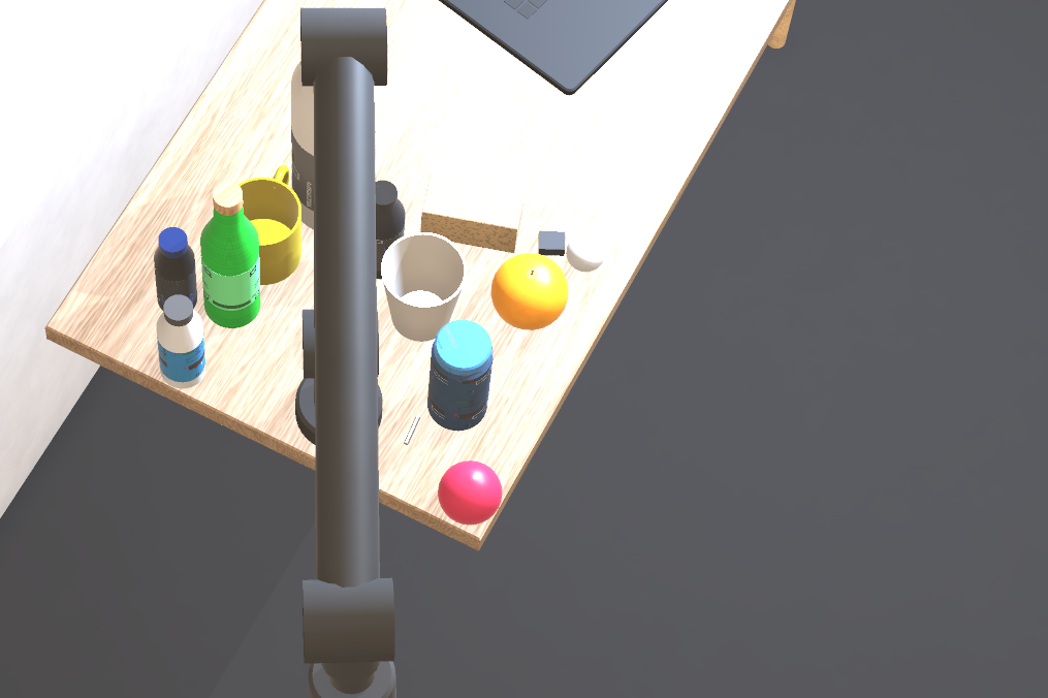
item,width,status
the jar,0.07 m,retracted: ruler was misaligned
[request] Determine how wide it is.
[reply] about 0.06 m
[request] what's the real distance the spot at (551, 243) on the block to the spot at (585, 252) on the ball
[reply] about 0.05 m
